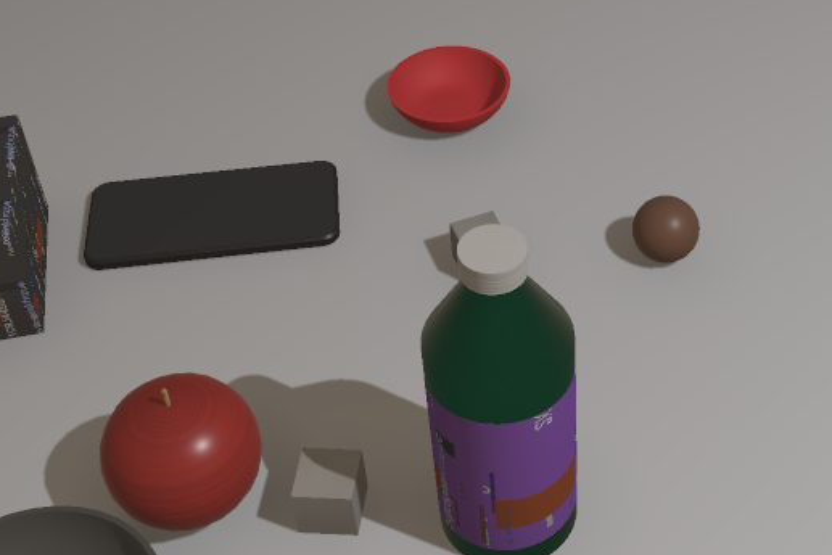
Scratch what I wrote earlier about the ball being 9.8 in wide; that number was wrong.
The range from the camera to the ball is 34 in.
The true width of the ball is 1.5 in.
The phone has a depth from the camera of 36 in.
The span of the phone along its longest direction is 5.9 in.
